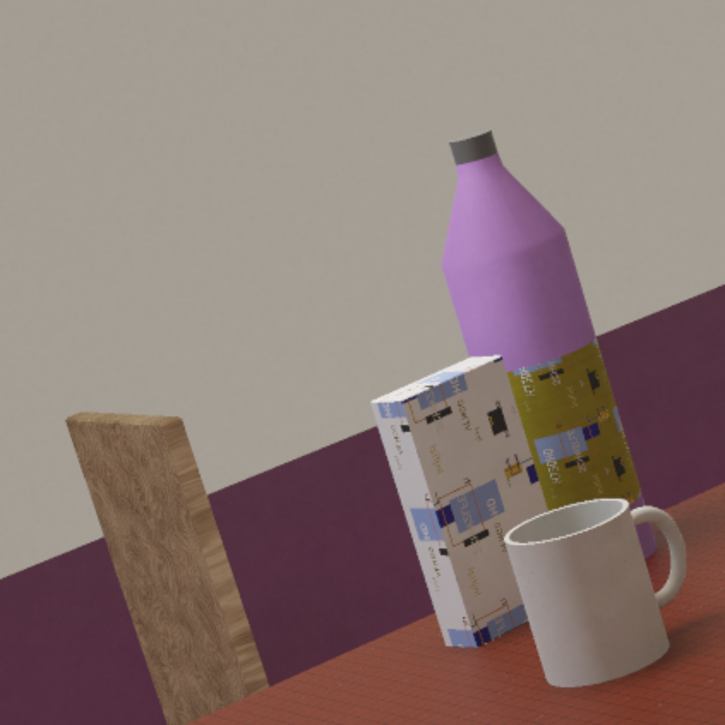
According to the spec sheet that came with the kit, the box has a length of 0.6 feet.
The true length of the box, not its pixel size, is 0.6 feet.
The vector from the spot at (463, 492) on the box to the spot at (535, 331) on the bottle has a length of 0.4 feet.
